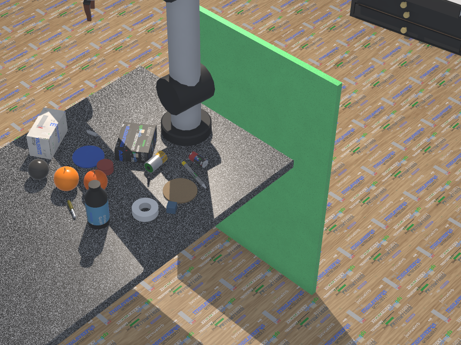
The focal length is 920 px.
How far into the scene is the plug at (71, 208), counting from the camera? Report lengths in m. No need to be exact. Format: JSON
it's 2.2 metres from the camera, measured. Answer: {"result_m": 2.2}
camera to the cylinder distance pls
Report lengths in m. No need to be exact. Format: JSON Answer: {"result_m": 2.3}
